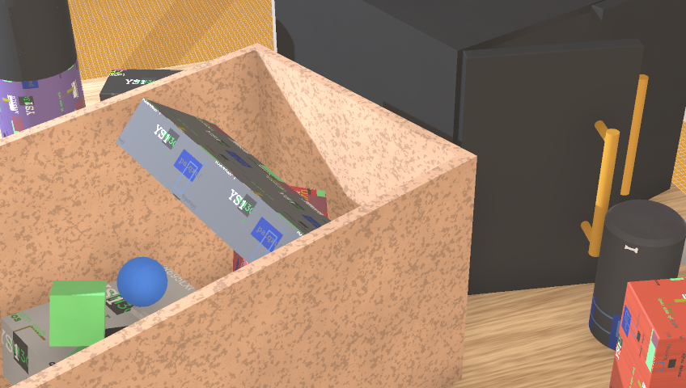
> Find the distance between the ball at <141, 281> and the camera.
about 81.5cm
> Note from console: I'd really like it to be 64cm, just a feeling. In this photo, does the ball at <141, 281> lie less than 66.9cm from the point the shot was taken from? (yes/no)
no
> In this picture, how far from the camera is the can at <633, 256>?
about 84.3cm
